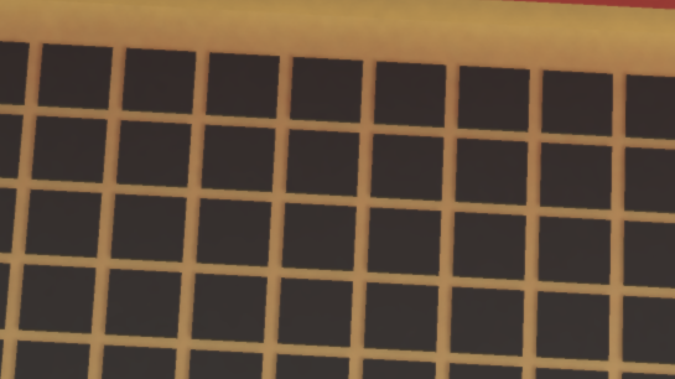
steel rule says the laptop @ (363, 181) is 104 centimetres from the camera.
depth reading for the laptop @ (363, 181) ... 104 centimetres
